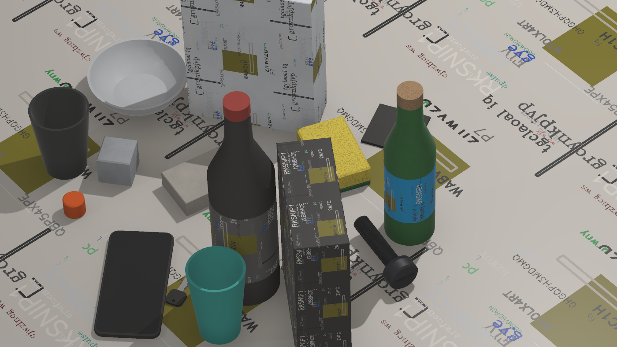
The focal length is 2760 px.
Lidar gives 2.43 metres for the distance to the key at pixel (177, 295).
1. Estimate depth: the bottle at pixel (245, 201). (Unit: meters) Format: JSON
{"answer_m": 2.32}
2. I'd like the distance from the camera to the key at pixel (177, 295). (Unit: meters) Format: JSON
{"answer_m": 2.43}
